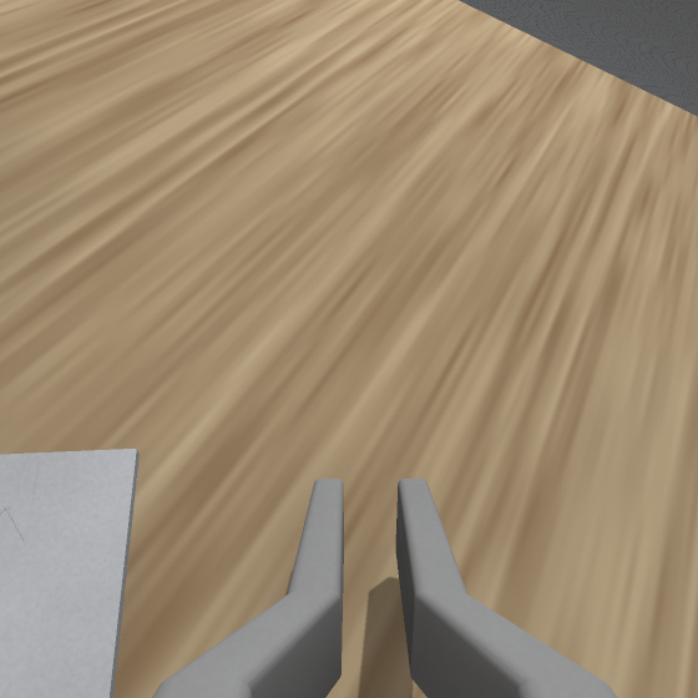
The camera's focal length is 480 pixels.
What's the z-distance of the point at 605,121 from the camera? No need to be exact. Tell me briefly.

That's 22 centimeters.

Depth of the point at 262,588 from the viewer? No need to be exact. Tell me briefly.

Maybe 9 centimeters.

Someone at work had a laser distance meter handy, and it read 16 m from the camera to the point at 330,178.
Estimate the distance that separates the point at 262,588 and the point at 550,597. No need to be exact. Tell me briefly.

Close to 6 centimeters.

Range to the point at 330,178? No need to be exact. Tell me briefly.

Roughly 16 centimeters. The 16 m figure must have the wrong number or unit.

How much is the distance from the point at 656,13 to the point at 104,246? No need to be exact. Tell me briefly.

They're about 289 centimeters apart.

